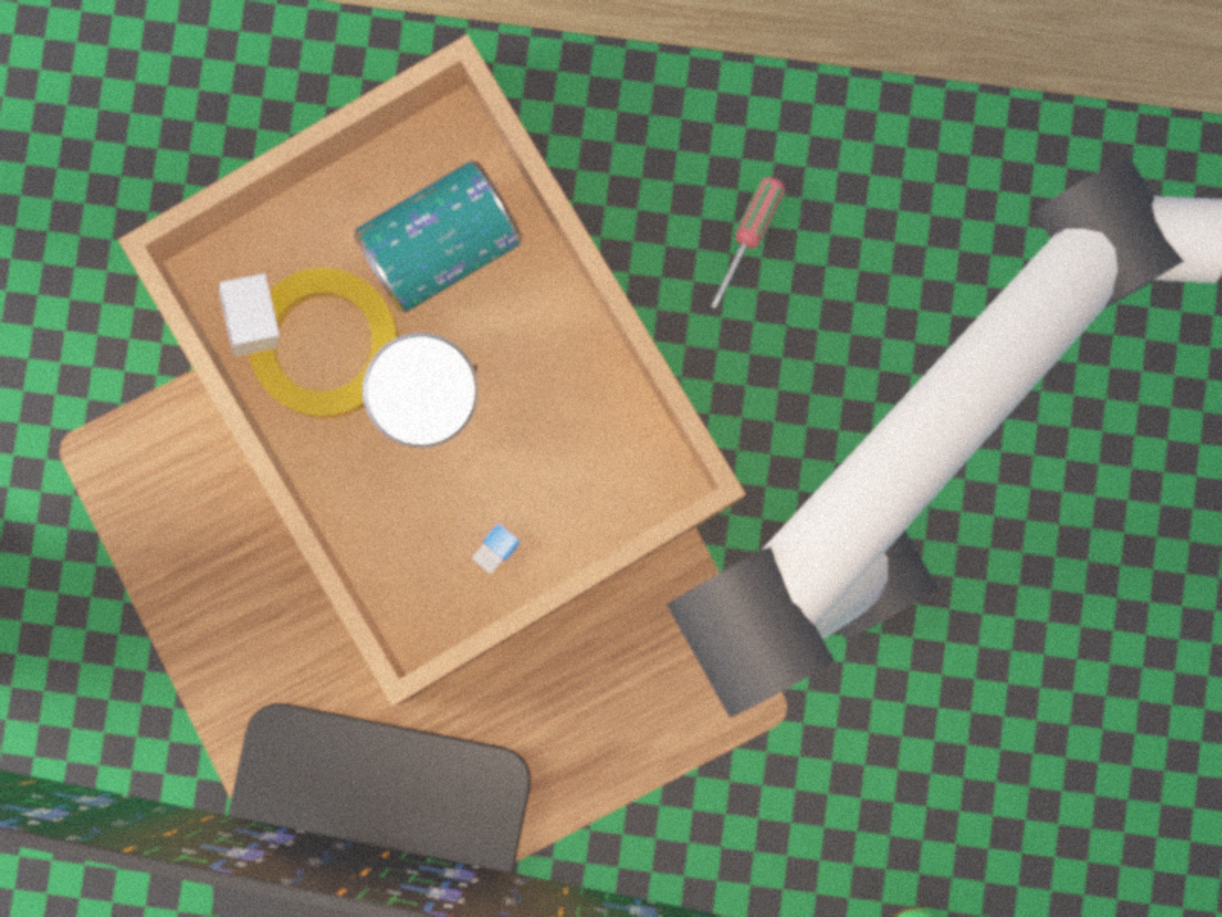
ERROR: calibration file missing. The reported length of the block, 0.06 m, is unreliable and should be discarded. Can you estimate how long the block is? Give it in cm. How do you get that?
Depth ≈ 168.8 cm
Edge pixels: (241, 279), (257, 351)
Span in pixels = √((257 − 241)² + (351 − 279)²) = 74 px
Focal length ≈ 2280 px
Physical span = depth × span in pixels / focal length = 168.8 × 74 / 2280 = 5.5 cm
